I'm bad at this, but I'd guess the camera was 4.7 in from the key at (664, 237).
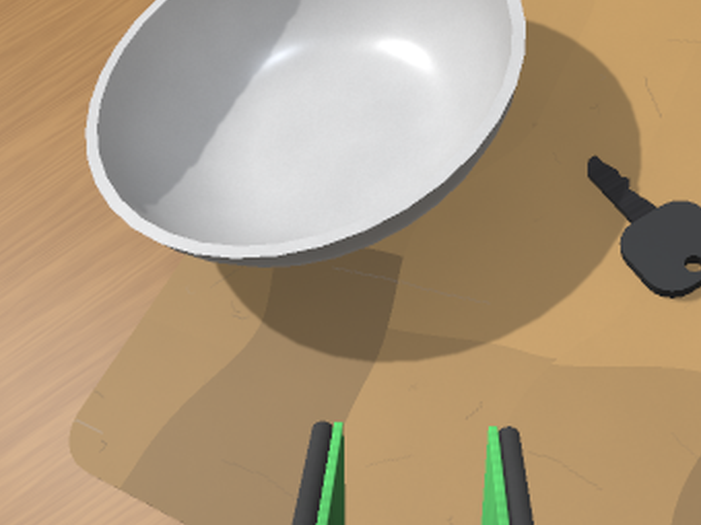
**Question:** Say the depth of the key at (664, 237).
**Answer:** 7.1 in

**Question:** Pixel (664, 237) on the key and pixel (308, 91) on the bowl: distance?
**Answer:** 4.1 in

